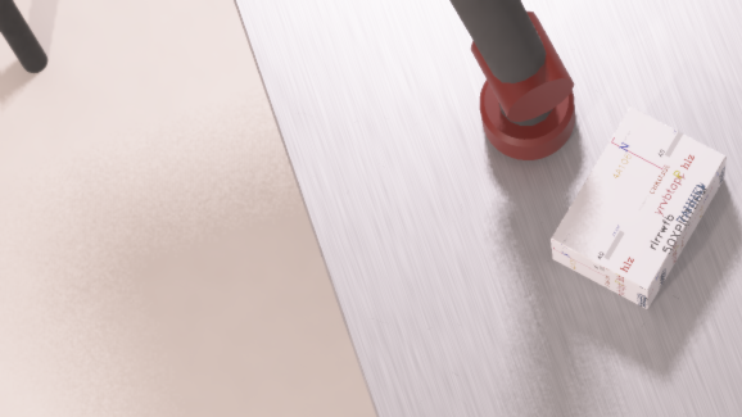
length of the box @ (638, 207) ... 12 centimeters
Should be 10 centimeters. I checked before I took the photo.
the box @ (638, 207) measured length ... 10 centimeters
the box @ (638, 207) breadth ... 7 centimeters
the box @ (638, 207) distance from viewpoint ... 137 centimeters
